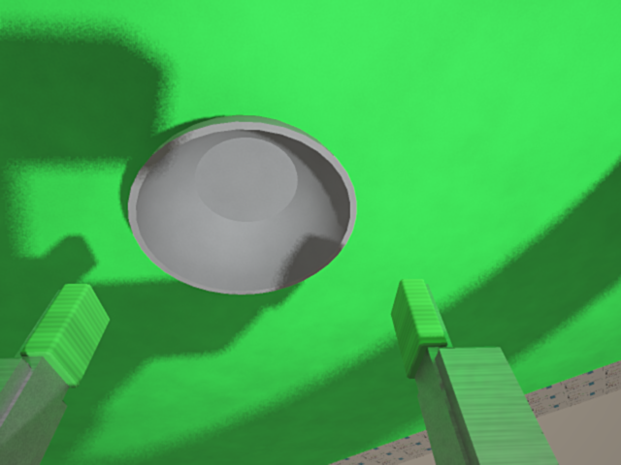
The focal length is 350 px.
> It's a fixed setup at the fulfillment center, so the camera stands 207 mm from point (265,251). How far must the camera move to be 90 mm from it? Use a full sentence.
That comes to 117 mm.
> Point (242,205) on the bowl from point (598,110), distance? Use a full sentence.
The Euclidean distance from point (242,205) on the bowl to point (598,110) measures 206 mm.
